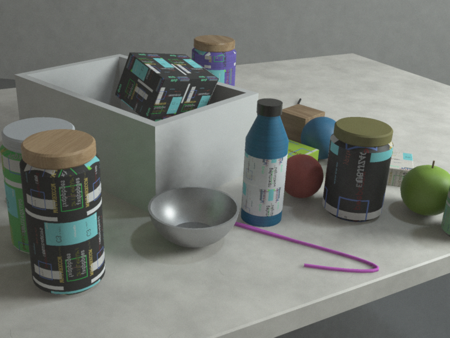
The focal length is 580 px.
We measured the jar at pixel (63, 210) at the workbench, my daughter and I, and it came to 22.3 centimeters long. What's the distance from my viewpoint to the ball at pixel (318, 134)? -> 120.9 centimeters
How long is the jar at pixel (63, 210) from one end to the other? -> 22.3 centimeters
